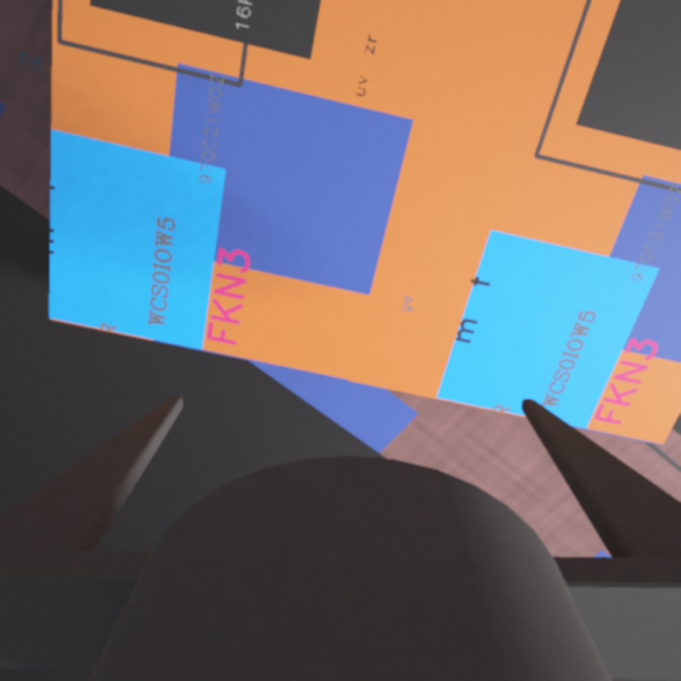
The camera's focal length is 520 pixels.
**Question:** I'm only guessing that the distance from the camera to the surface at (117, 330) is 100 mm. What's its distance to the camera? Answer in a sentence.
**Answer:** That's 197 mm.

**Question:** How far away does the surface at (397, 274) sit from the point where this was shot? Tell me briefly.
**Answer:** Roughly 187 mm from the viewpoint.

